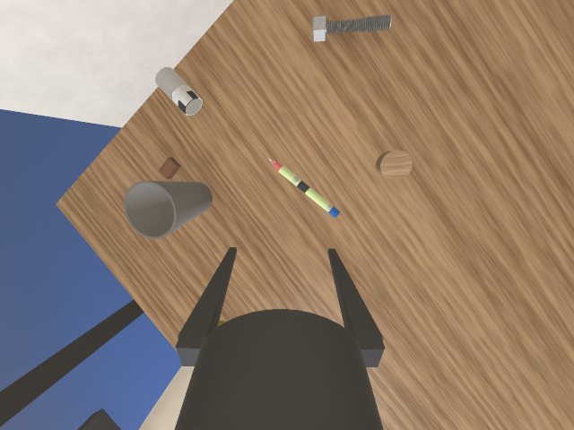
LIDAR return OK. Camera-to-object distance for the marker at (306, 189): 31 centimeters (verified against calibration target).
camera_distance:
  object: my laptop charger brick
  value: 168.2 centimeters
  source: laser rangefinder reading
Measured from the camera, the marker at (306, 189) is 31 centimeters away.
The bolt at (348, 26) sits 25.7 centimeters from the camera.
